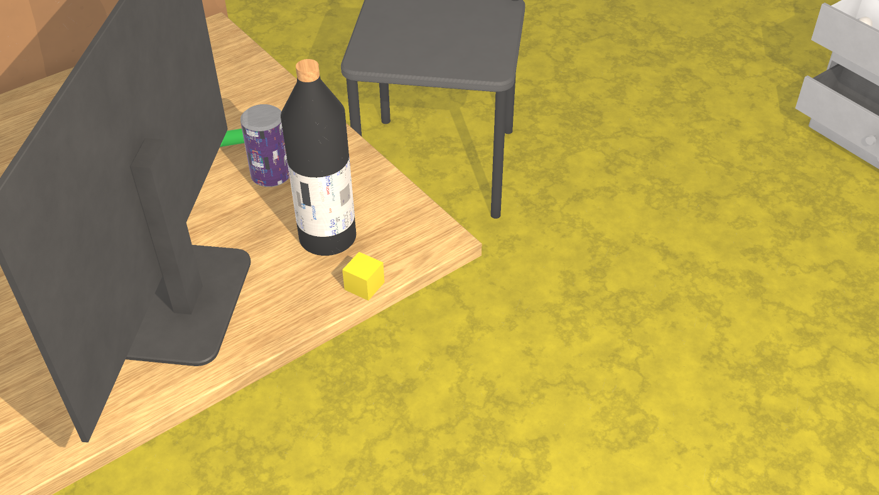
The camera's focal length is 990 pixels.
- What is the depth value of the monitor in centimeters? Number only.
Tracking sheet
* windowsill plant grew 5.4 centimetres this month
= 119.5
